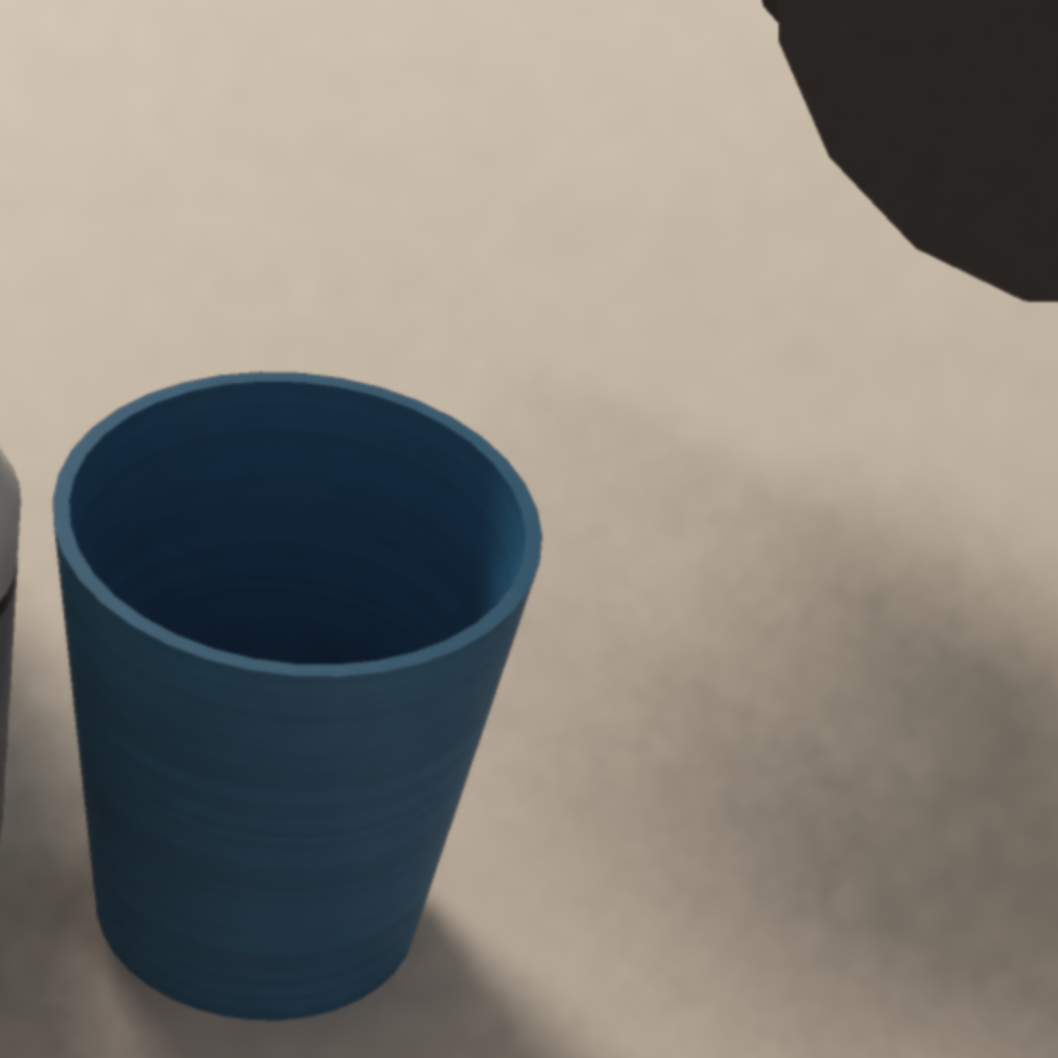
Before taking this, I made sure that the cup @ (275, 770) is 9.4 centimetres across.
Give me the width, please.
9.4 centimetres
